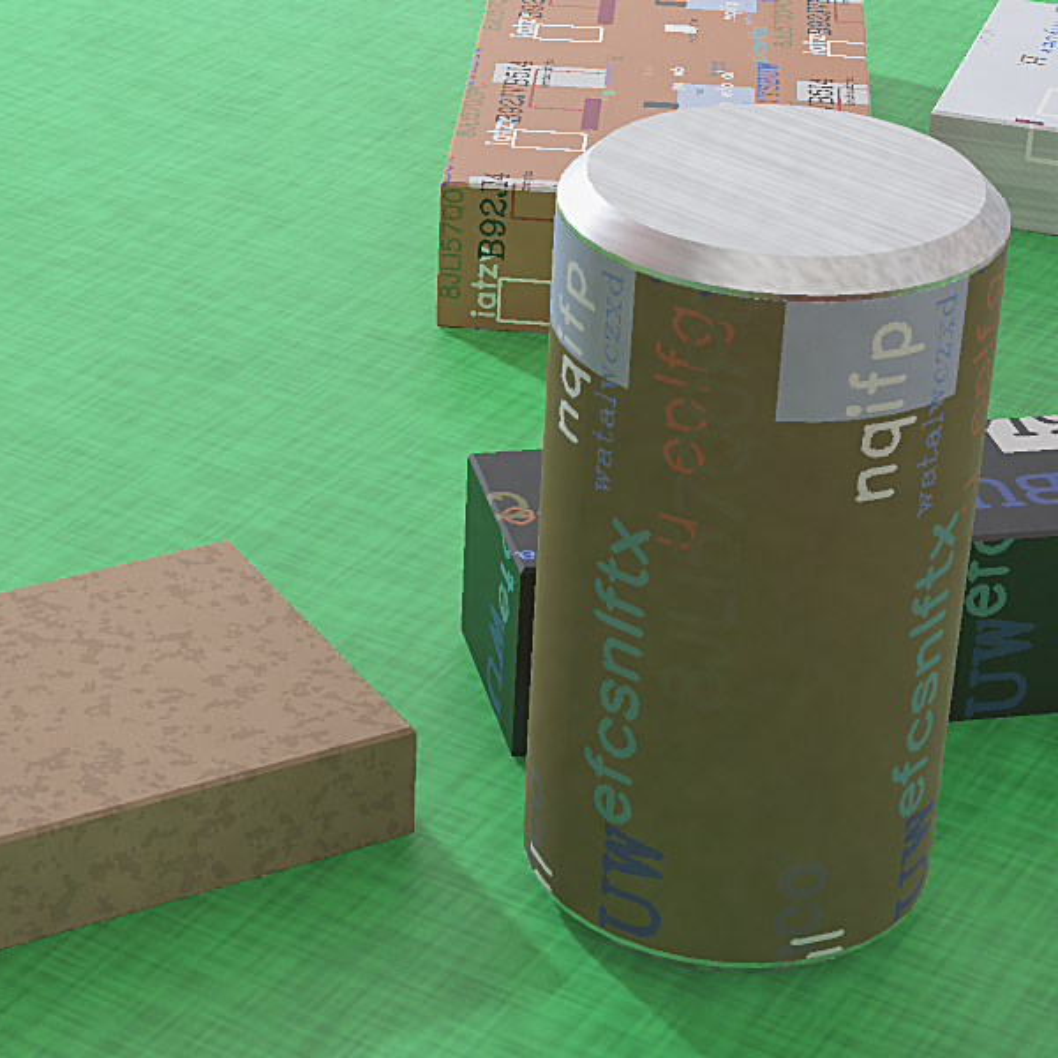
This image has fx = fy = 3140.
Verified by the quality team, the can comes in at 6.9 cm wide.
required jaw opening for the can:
6.9 cm
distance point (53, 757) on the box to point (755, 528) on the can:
13.3 cm
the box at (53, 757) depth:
53.9 cm
